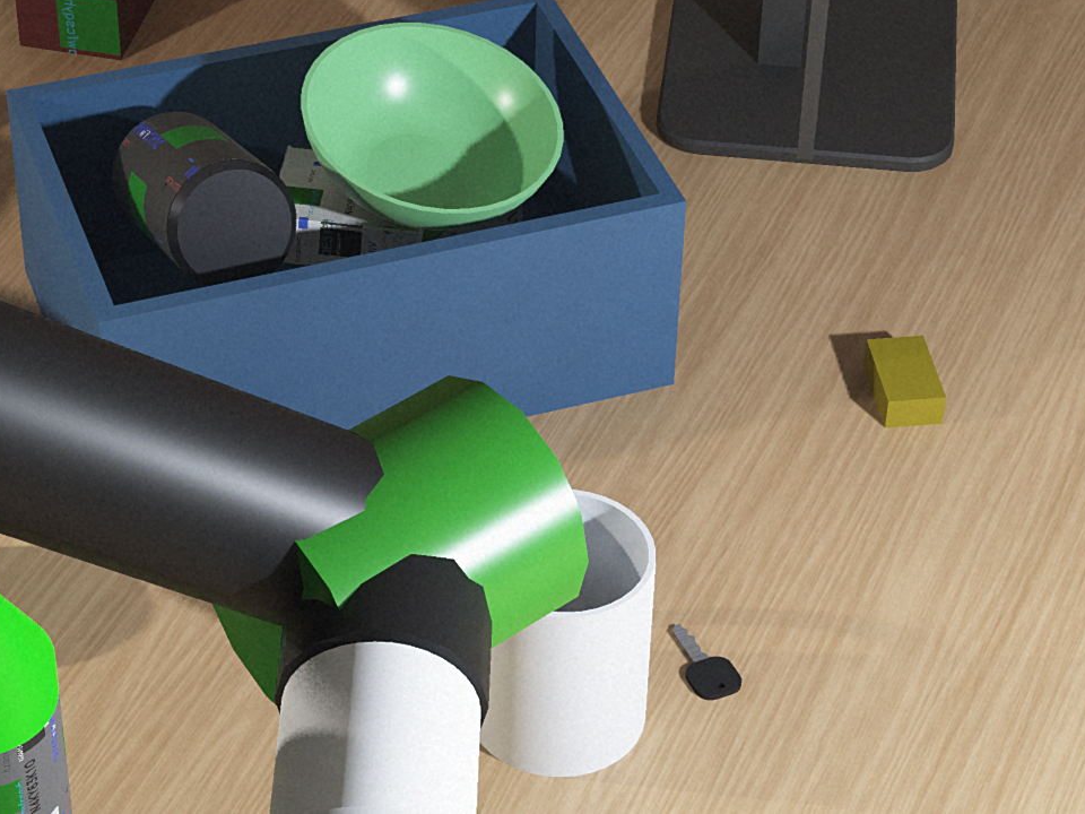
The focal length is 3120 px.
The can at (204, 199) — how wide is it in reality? 6 centimetres
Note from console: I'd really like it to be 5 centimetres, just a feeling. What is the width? 6 centimetres
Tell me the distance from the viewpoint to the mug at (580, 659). 137 centimetres
